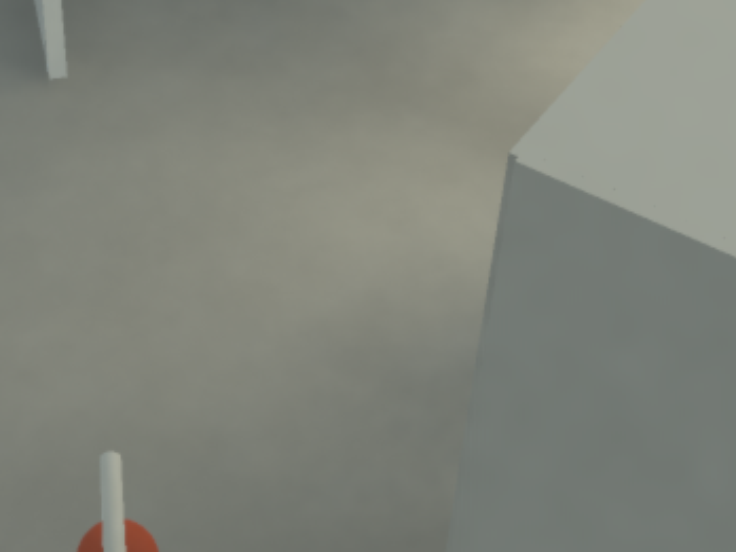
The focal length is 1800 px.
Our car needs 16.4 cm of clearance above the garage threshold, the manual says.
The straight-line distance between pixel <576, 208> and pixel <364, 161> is 84.5 cm.
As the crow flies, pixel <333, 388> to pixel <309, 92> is 31.2 cm.
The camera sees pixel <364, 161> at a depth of 137.1 cm.
